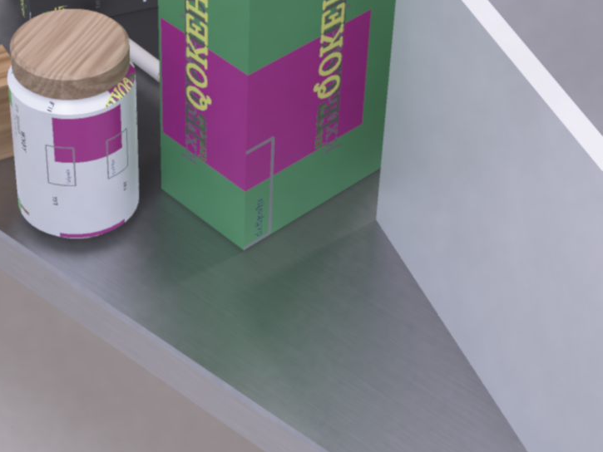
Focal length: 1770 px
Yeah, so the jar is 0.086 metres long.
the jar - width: 0.046 metres
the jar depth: 0.632 metres
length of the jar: 0.086 metres
